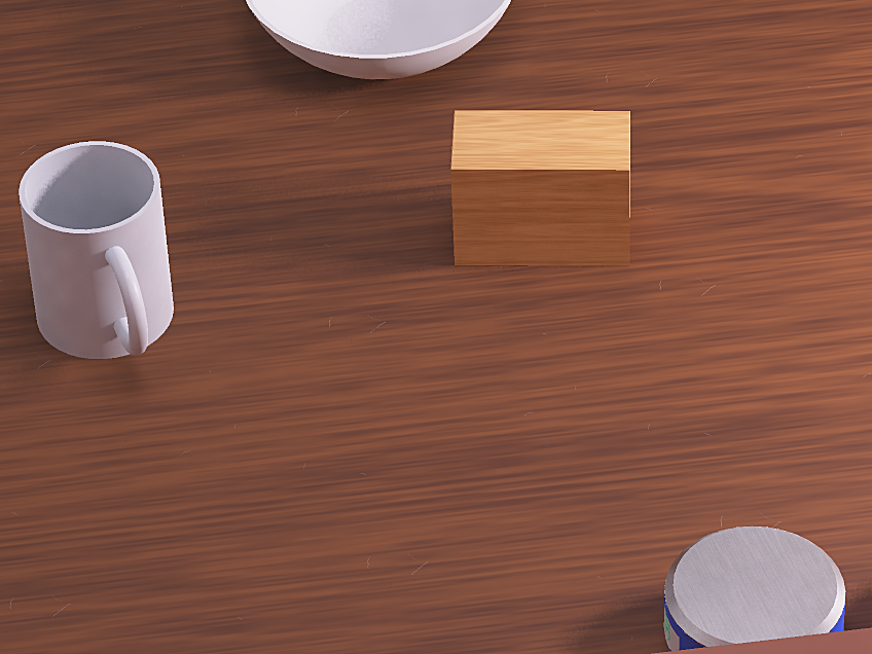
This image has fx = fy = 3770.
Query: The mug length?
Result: ~0.11 m
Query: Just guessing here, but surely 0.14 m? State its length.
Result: ~0.11 m
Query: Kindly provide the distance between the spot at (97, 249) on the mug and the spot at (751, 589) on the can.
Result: ~0.38 m
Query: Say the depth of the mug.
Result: ~1.91 m
